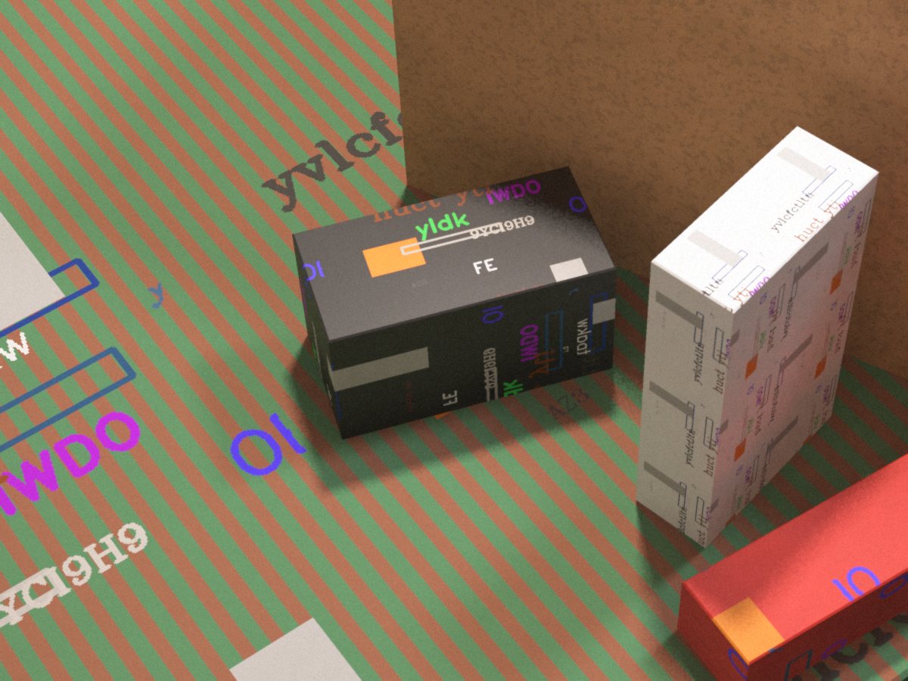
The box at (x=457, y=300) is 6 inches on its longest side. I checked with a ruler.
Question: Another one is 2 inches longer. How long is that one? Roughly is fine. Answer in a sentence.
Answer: Going by the figure you gave, it's 8 inches.

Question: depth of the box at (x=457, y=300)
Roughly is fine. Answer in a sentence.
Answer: It's 35 inches away.

